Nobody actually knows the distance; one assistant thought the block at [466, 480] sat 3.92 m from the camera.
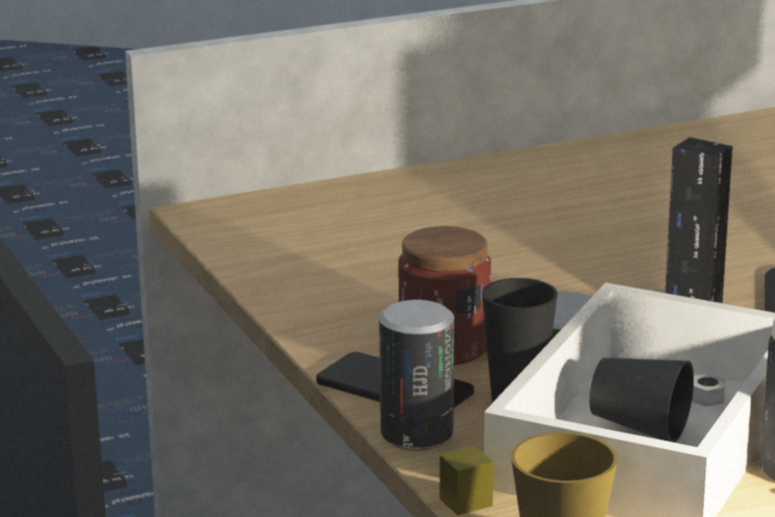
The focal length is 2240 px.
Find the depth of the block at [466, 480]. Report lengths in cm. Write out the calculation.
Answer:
Actual size ≈ 4.5 cm
Endpoints: (440, 480), (492, 480)
Apparent size = 492 - 440 = 52 px
Depth = focal length × actual size / apparent size = 2240 × 4.5 / 52 = 193.8 cm
